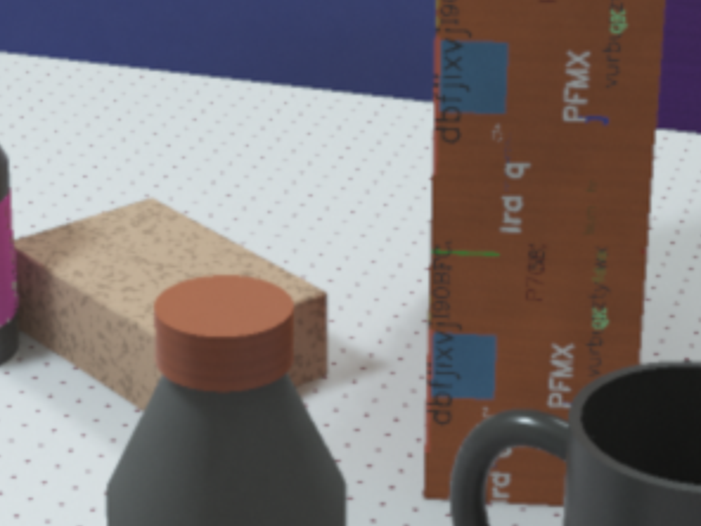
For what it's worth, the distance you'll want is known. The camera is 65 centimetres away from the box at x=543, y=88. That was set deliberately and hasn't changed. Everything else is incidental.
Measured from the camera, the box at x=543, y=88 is 65 centimetres away.
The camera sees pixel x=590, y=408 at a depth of 59 centimetres.
